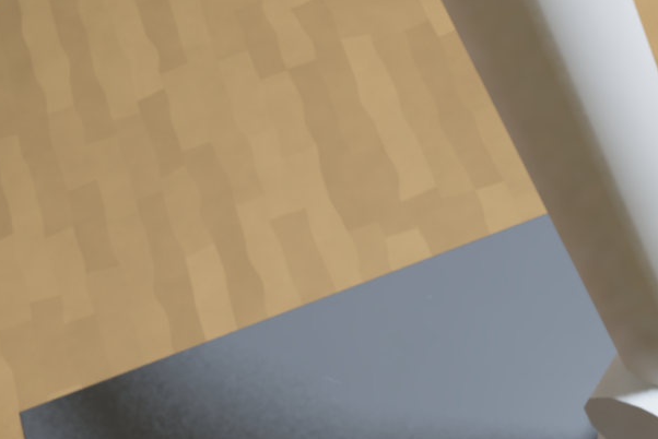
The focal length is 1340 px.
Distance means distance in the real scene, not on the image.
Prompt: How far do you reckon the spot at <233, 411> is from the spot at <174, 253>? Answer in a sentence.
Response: Measured in 3D, the distance from the spot at <233, 411> to the spot at <174, 253> is 115.7 cm.

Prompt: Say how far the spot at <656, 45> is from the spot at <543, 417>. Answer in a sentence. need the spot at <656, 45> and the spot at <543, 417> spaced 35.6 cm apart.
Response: As the crow flies, the spot at <656, 45> to the spot at <543, 417> is 131.5 cm.

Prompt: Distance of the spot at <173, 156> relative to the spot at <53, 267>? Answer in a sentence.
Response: Between the spot at <53, 267> and the spot at <173, 156>, the distance is 24.9 cm.

